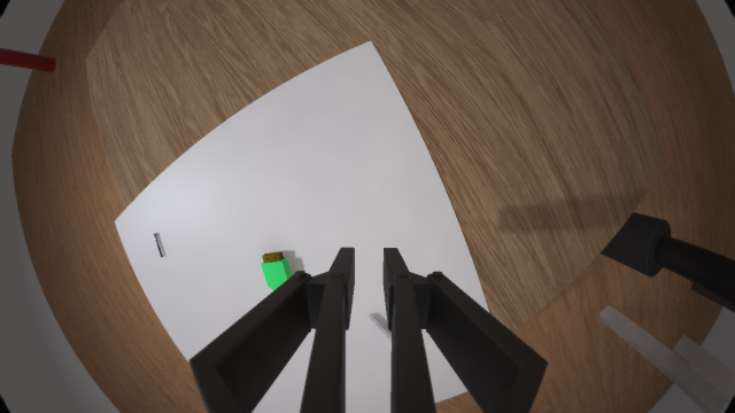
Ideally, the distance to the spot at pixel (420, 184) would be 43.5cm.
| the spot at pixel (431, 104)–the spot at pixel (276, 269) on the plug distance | 21.5cm |
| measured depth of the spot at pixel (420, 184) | 22.9cm |
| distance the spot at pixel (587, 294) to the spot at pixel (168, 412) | 309.5cm |
